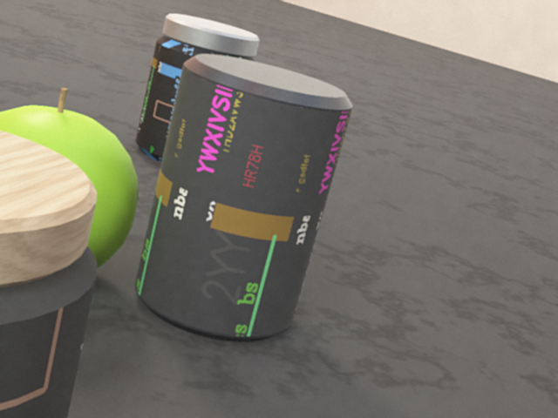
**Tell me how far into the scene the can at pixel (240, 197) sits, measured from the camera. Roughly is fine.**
About 34 cm.

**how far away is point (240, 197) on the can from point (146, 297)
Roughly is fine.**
About 7 cm.

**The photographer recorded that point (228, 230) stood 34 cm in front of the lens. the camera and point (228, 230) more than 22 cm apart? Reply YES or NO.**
YES.

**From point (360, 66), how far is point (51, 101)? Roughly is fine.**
About 101 cm.

